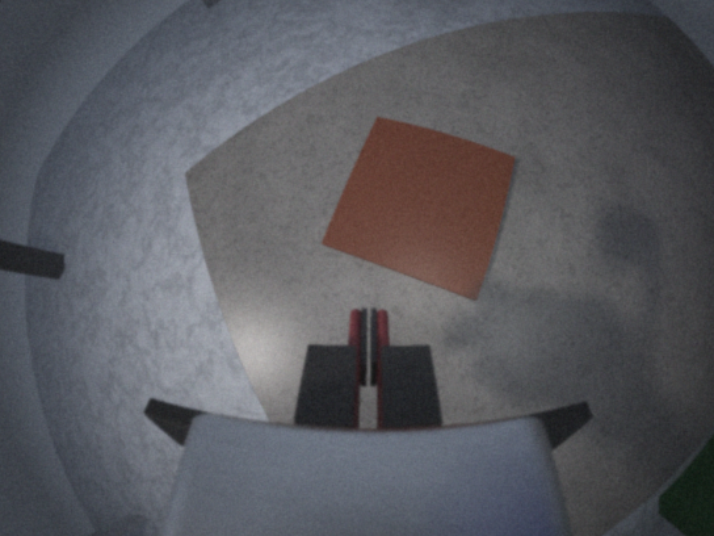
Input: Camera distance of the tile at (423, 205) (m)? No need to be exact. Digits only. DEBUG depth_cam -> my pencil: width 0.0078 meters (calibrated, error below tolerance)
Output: 0.18
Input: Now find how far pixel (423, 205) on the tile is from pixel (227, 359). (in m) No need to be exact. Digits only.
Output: 1.2
